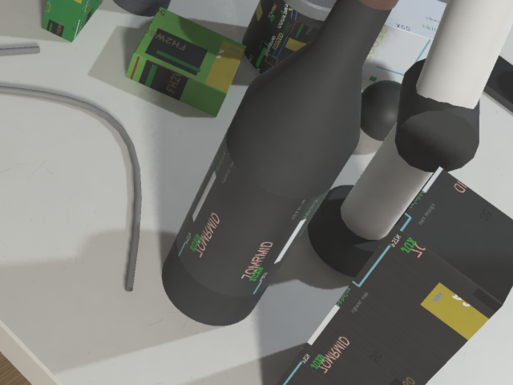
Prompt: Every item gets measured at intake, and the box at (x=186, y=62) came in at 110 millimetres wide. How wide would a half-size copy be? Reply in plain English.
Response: It works out to 55 millimetres.

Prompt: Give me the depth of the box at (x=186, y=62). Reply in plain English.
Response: The box at (x=186, y=62) sits 1042 millimetres from the camera.

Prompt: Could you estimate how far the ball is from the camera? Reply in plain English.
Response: Along the camera's viewing axis, the ball is 1085 millimetres out.

